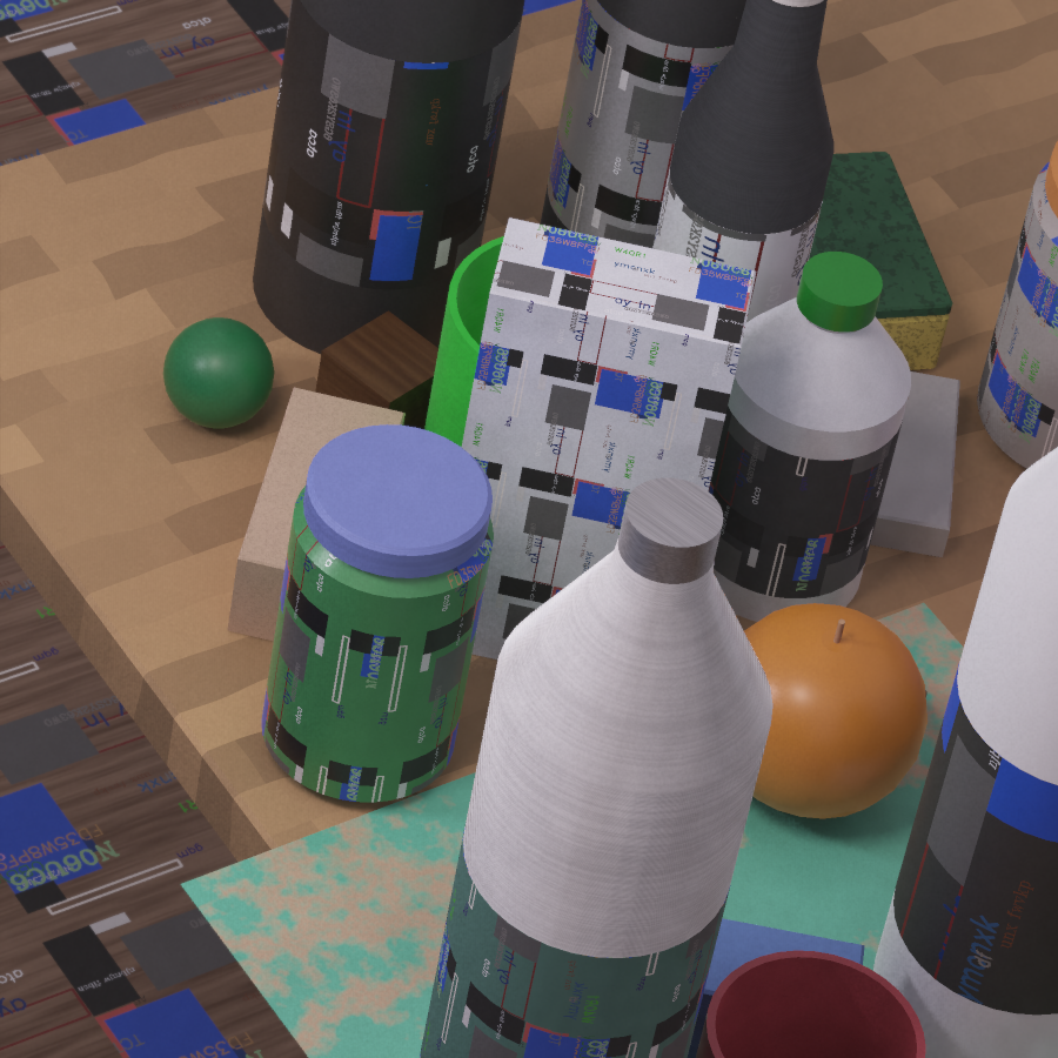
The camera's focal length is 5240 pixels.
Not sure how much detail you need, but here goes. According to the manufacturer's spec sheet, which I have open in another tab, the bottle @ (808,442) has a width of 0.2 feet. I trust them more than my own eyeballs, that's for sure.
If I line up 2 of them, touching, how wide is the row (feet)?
0.4 feet

